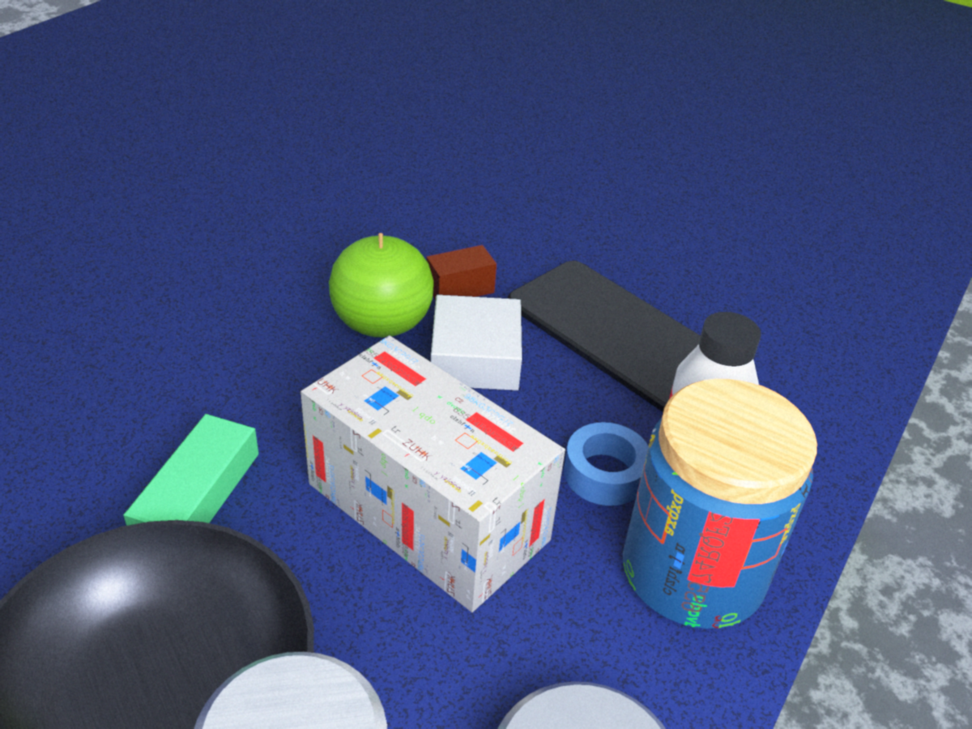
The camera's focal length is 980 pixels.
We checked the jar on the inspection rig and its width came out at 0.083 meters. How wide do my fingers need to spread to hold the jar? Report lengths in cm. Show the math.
Real span = 8.3 cm (your figure)
So the width is 8.3 cm.
